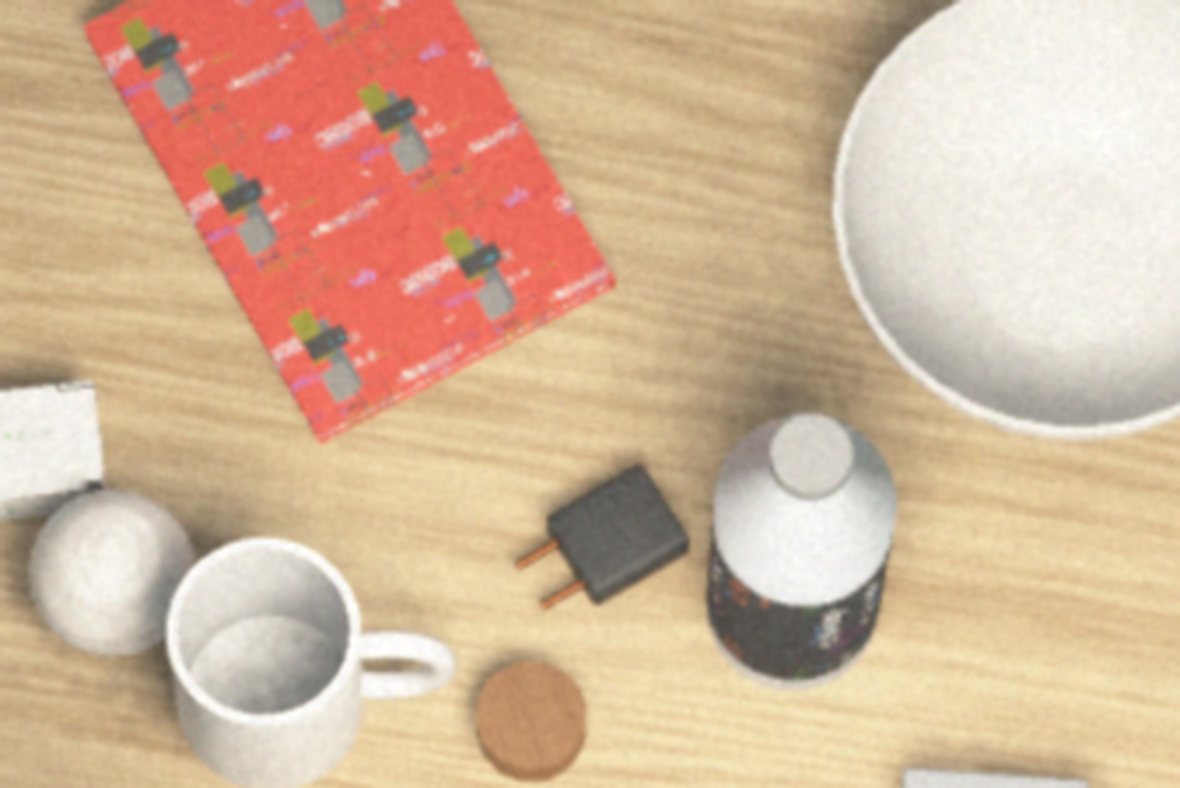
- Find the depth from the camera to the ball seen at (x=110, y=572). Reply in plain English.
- The depth is 3.24 meters.
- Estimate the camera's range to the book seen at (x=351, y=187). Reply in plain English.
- Estimated at 3.33 meters.
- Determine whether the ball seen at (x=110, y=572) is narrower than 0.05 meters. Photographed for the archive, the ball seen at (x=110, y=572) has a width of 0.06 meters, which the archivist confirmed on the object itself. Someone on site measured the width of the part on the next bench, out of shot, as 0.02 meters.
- No
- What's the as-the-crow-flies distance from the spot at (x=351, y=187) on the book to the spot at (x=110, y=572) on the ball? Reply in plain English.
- 0.21 meters
